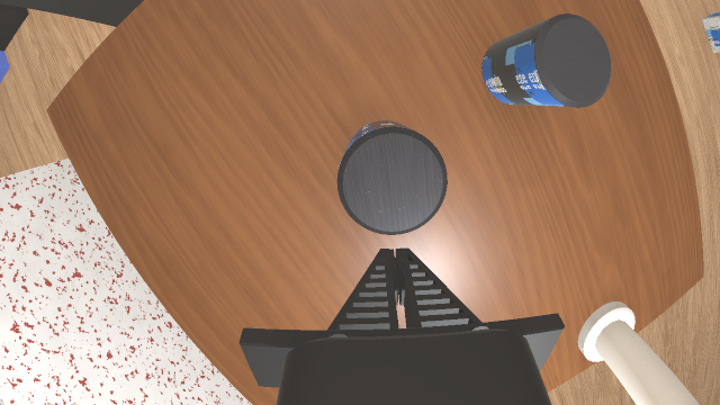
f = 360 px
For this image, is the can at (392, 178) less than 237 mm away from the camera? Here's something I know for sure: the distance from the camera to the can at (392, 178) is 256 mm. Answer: No
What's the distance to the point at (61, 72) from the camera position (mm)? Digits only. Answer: 1175
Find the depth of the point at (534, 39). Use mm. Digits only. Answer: 220
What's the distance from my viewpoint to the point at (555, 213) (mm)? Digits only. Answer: 388
